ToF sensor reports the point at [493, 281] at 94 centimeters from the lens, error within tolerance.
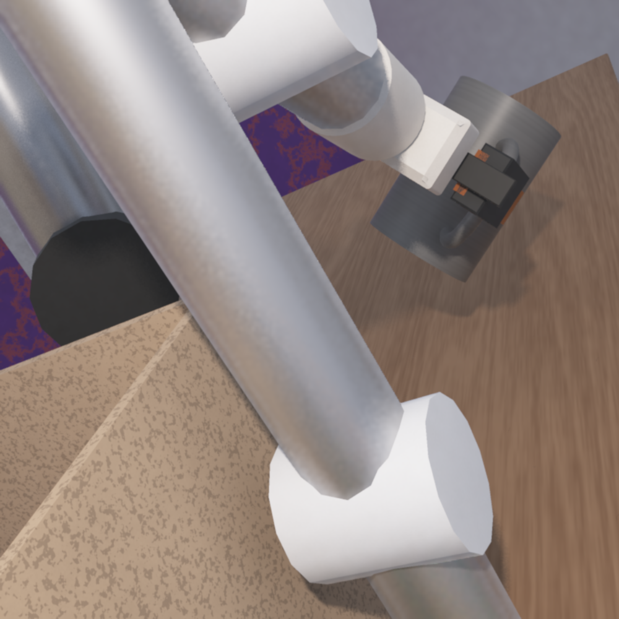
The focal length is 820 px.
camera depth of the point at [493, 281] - 94 centimeters
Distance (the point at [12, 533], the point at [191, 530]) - 27 centimeters
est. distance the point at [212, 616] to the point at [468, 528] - 11 centimeters
